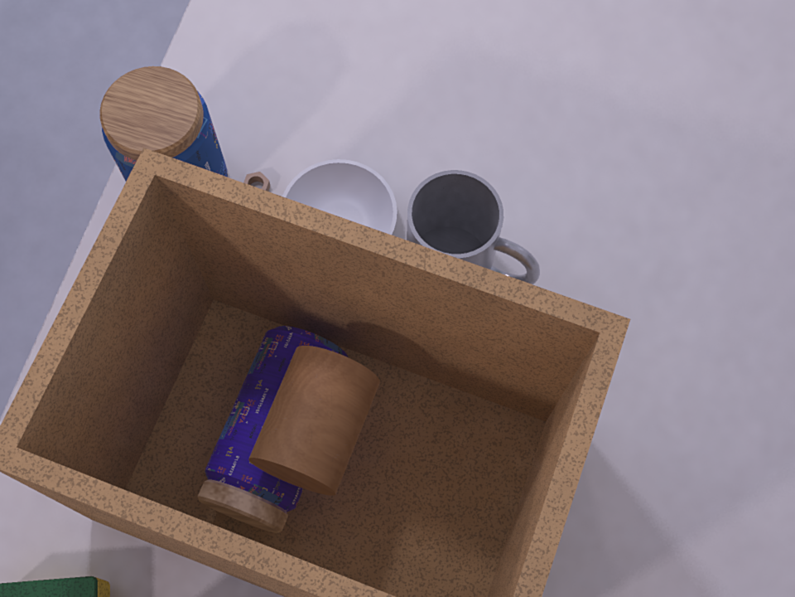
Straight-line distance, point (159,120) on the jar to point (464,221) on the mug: 0.245 metres.
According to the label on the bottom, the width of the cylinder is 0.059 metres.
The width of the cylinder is 0.059 metres.
